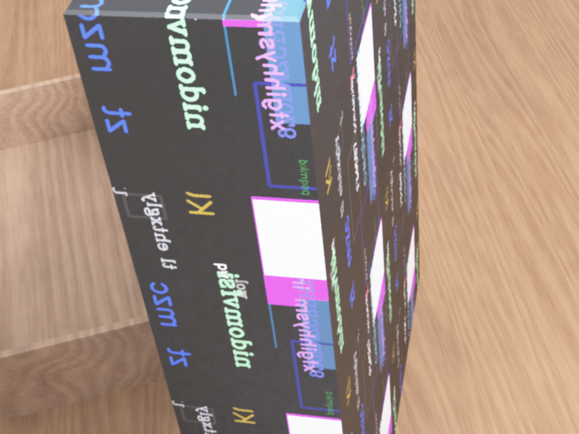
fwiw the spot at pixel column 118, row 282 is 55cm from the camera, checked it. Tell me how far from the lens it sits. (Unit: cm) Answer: I'll go with the given 55cm.
